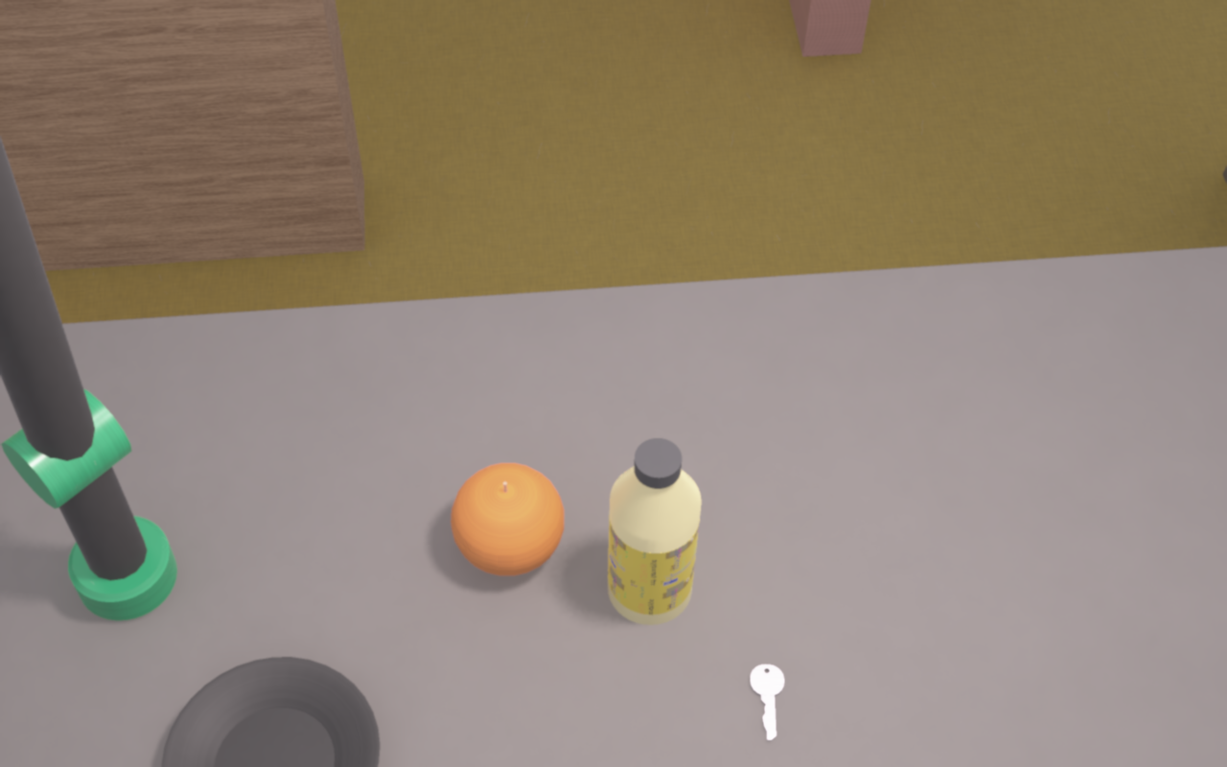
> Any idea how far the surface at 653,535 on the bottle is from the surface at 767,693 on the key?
15.1 cm
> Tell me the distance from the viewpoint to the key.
109.2 cm
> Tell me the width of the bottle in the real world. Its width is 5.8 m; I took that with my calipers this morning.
About 5.8 cm, going by the photo. Is 5.8 m a typo?
